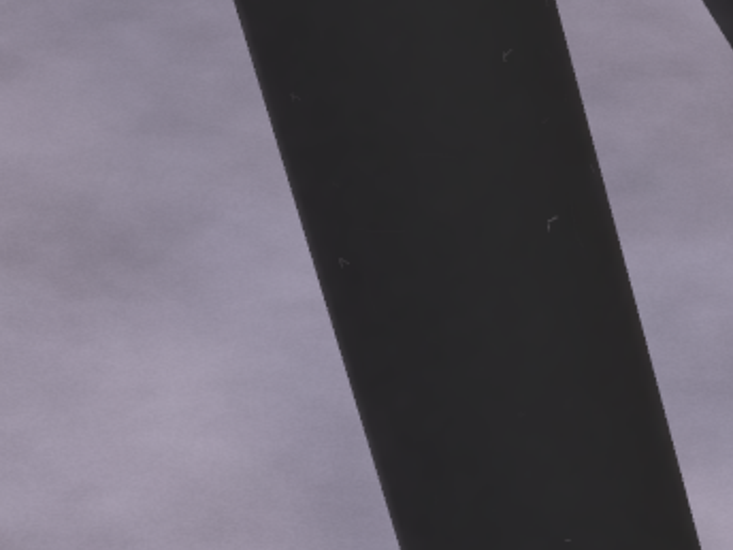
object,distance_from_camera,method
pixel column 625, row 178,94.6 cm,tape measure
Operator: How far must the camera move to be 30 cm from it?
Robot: 64.6 cm
